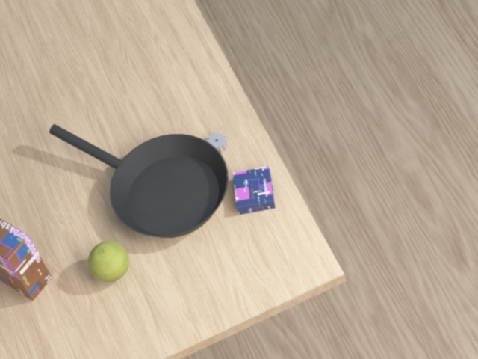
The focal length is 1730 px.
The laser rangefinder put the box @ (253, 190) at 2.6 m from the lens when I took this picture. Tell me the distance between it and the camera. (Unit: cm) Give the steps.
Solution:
Distance from the camera = 260.0 cm (given)
So the depth is 260.0 cm.
